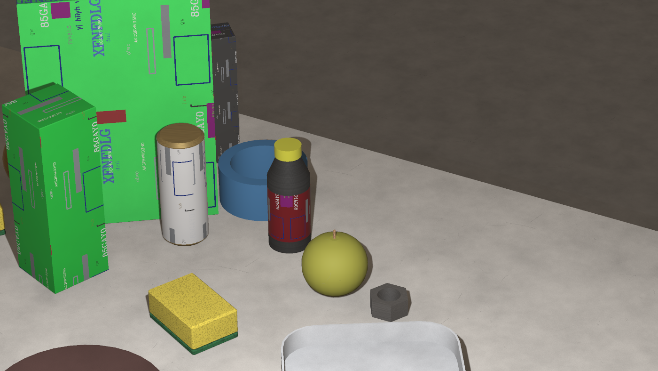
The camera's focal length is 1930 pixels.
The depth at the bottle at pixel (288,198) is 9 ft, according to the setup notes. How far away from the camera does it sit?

That's given as 9 ft.

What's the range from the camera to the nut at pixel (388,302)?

9 ft from the camera.

